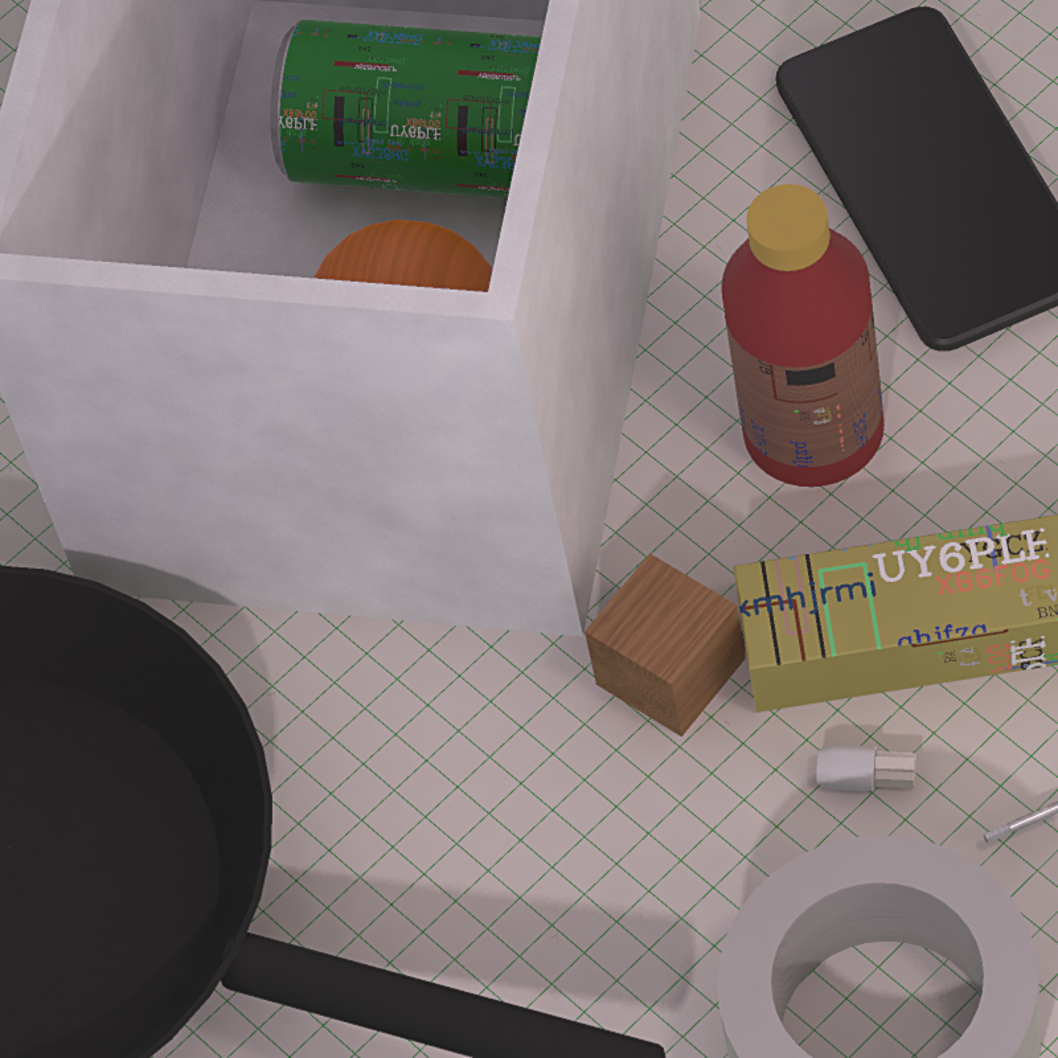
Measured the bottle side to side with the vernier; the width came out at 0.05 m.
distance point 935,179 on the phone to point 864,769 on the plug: 0.25 m
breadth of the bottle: 0.05 m
